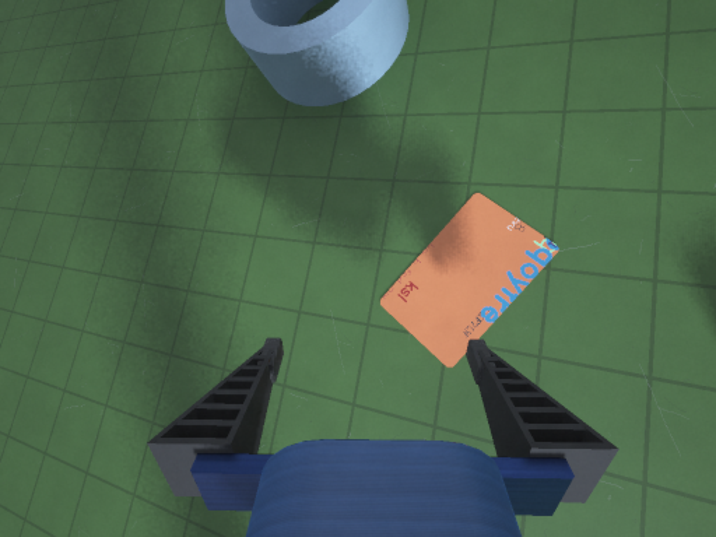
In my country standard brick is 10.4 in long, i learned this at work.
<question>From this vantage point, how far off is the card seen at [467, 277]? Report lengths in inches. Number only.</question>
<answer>7.5</answer>
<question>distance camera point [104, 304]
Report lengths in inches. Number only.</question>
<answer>10.6</answer>
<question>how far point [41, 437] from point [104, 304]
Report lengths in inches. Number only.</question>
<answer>4.2</answer>
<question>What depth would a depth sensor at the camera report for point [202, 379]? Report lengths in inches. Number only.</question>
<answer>9</answer>
